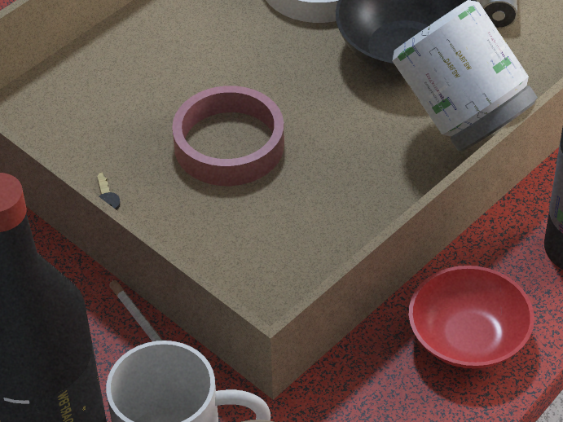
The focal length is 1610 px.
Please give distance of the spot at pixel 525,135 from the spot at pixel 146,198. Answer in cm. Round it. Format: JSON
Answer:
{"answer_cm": 31}
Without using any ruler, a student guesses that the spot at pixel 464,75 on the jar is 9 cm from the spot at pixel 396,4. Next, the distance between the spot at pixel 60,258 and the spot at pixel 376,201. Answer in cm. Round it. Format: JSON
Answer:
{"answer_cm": 25}
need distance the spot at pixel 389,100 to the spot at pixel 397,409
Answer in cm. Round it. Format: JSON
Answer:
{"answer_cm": 31}
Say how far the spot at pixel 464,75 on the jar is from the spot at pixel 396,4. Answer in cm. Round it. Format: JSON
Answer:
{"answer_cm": 21}
